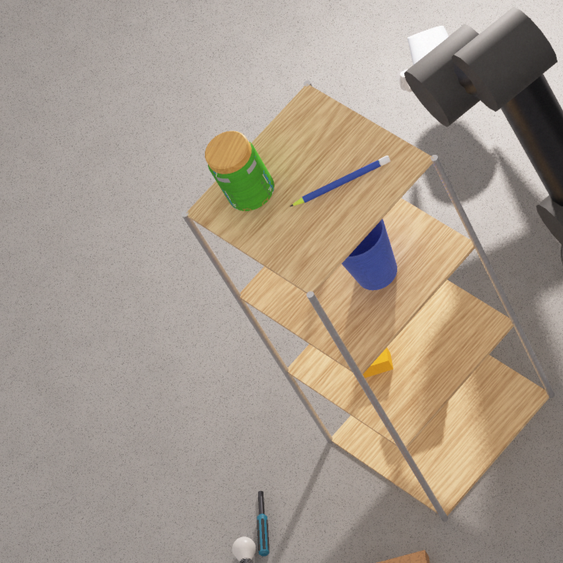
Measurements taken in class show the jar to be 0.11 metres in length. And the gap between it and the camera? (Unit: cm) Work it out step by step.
Physical size = 11.0 cm (as stated)
Edges: (218, 135), (260, 206)
Size in the image = sqrt((260 - 218)**2 + (206 - 135)**2) = 82 px
Focal length ~ 2710 px
Distance from the camera = focal length * physical size / size in the image = 2710 * 11.0 / 82 = 363.5 cm
